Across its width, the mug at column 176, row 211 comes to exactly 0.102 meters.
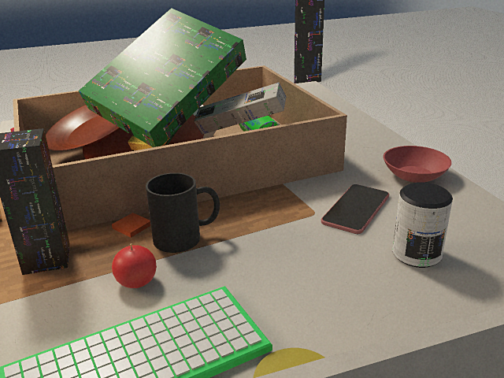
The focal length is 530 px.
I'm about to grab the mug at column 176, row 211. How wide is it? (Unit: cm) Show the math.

Actual size = 10.2 cm (your figure)
So the width is 10.2 cm.
